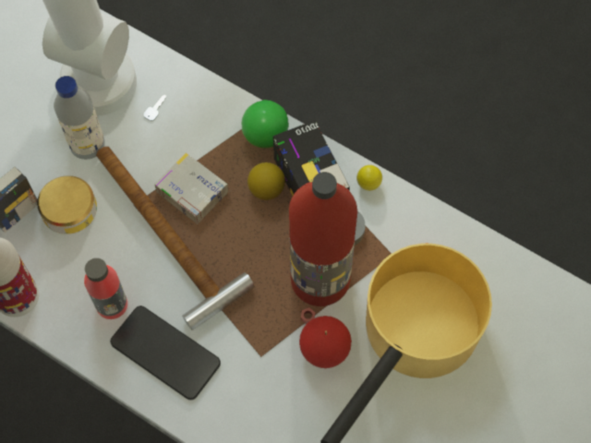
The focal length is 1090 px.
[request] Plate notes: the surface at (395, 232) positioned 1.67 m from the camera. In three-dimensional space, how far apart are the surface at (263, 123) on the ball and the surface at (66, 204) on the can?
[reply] 0.32 m
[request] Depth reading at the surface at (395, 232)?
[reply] 1.67 m
